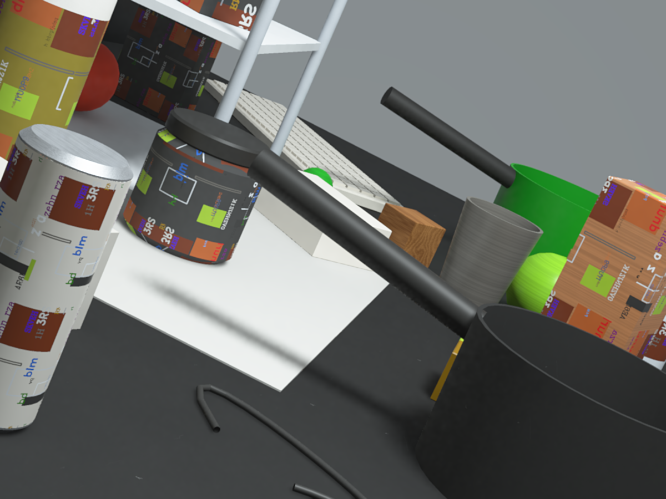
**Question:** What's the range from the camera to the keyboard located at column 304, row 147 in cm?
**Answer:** About 157.5 centimeters

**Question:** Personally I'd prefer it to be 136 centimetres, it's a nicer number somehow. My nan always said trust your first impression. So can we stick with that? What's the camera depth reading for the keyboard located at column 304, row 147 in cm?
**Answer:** About 157.5 centimeters

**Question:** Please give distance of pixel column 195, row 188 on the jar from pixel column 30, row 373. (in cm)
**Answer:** About 38.3 centimeters

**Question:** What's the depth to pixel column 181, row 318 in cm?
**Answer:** About 83.3 centimeters

